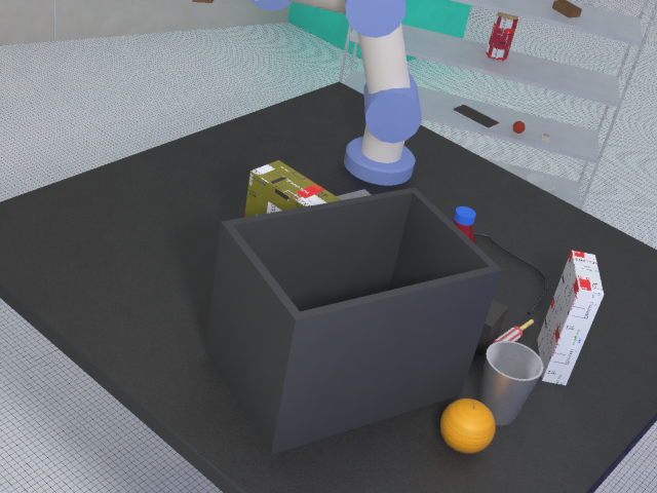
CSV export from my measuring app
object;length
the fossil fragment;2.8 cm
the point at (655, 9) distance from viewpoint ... 265.4 cm.
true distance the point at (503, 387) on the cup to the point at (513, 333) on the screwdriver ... 20 cm.
